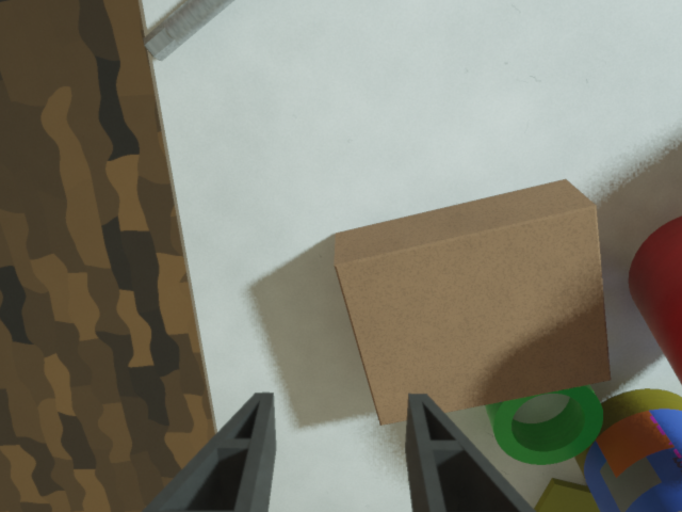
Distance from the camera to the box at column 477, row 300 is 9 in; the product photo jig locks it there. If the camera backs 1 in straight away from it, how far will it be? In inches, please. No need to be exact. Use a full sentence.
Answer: That comes to 10 in.
